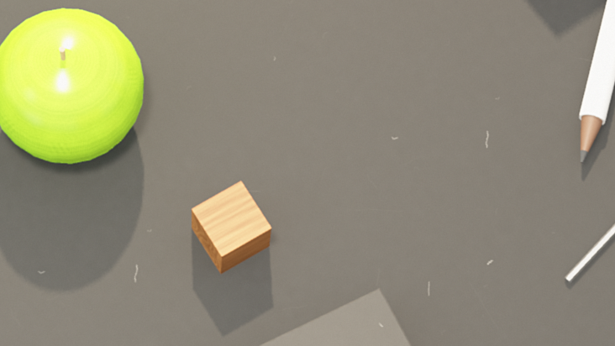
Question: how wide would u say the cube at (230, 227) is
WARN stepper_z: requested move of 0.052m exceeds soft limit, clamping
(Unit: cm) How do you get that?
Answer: Depth ≈ 100.8 cm
Edge pixels: (202, 244), (259, 210)
Size in the image = √((259 − 202)² + (244 − 210)²) = 66 px
Focal length ≈ 2260 px
Actual size = depth × size in the image ÷ focal length = 100.8 × 66 ÷ 2260 = 2.9 cm
